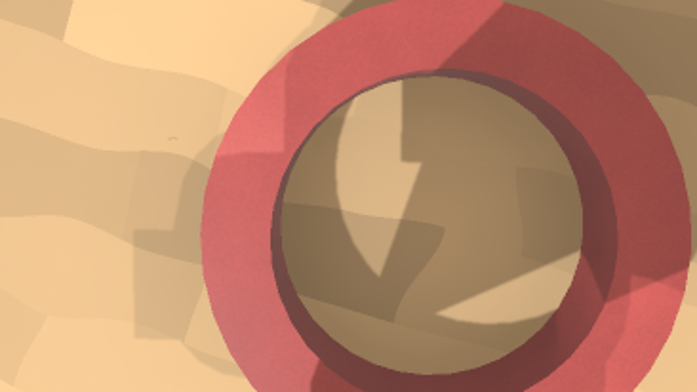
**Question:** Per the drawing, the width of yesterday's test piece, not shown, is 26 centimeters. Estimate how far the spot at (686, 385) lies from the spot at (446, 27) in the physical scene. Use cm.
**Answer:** 11

